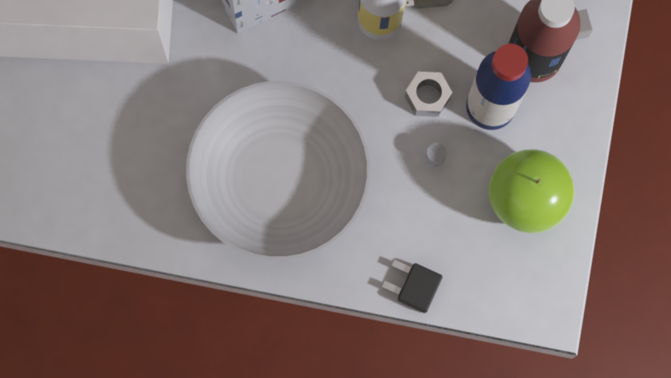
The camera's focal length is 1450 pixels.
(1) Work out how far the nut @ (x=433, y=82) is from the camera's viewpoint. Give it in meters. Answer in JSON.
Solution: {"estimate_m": 1.39}
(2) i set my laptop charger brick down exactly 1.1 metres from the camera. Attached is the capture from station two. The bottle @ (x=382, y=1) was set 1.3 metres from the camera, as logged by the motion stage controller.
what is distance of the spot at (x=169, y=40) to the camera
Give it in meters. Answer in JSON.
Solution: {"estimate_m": 1.38}
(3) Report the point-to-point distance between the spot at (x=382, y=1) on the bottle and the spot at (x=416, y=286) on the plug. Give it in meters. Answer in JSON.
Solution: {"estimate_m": 0.26}
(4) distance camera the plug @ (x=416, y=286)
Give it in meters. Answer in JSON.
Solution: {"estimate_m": 1.32}
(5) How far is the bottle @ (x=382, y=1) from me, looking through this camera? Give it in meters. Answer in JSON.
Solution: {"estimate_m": 1.3}
